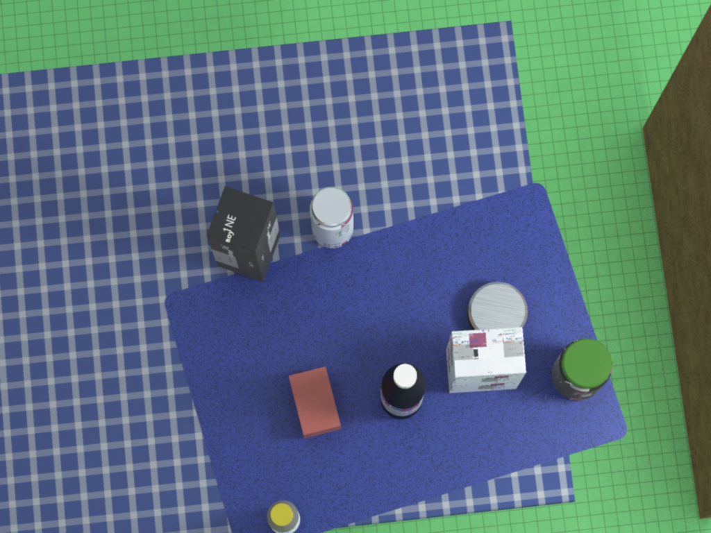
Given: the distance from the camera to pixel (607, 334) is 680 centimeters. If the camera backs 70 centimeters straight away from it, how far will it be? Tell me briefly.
That would be 750 centimeters.
